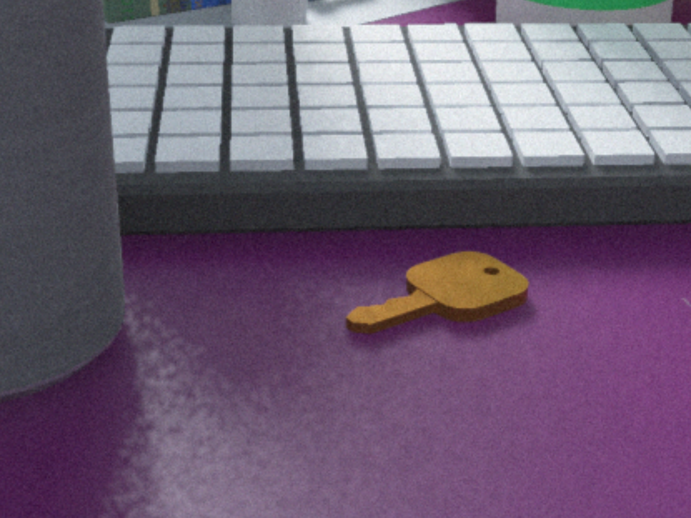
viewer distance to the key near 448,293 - 0.326 m.
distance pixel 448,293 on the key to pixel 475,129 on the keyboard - 0.071 m.
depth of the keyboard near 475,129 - 0.381 m.
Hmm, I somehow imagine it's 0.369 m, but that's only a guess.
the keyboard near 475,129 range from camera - 0.381 m.
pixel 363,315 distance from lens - 0.317 m.
